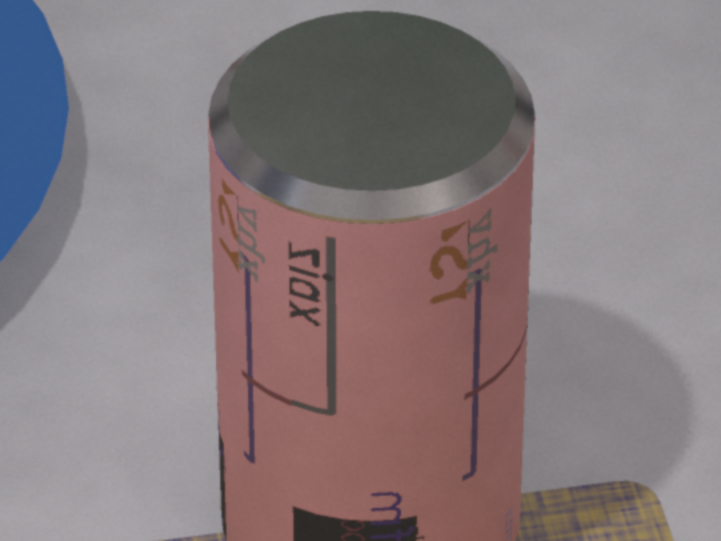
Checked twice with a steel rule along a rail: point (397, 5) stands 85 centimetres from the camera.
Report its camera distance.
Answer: 85 centimetres
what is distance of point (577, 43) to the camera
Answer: 84 centimetres
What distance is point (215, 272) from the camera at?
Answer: 68 centimetres
